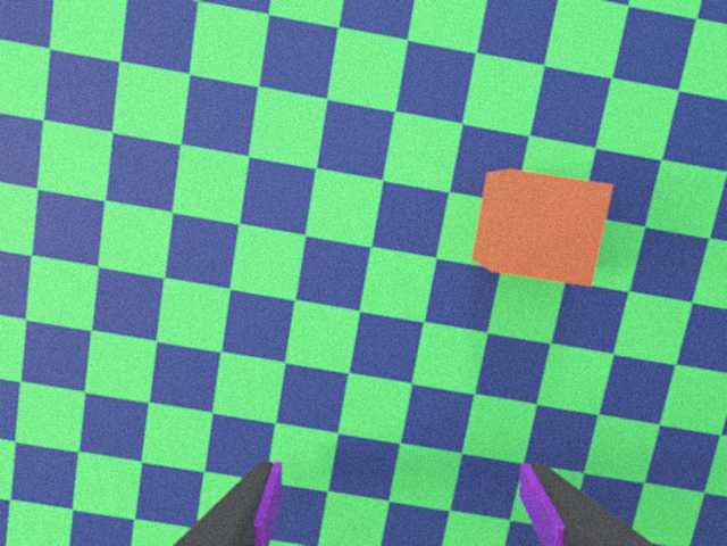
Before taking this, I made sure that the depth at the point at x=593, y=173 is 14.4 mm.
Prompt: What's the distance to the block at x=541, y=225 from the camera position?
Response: 12.3 cm

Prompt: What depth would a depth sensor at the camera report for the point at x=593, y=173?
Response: 14.4 mm can't be right. It looks like about 14.4 cm.

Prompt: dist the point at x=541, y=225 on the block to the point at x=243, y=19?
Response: 8.9 cm

